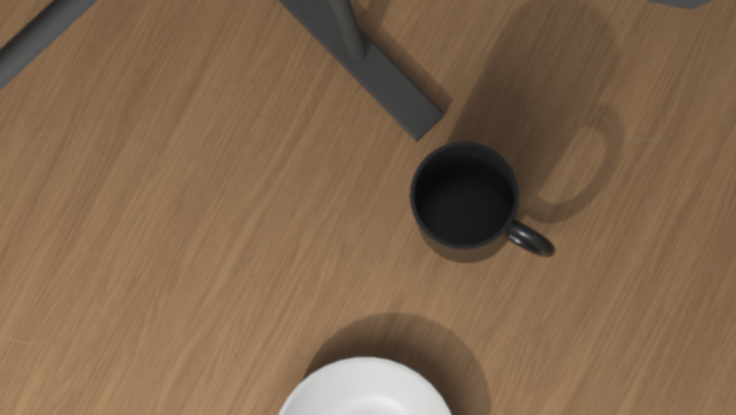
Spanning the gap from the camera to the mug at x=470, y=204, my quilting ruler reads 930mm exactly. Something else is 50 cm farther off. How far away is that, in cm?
That would be 143 cm.
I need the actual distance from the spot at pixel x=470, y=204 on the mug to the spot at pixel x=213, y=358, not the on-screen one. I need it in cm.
A string stretched from the spot at pixel x=470, y=204 on the mug to the spot at pixel x=213, y=358 would measure 19.1 cm.
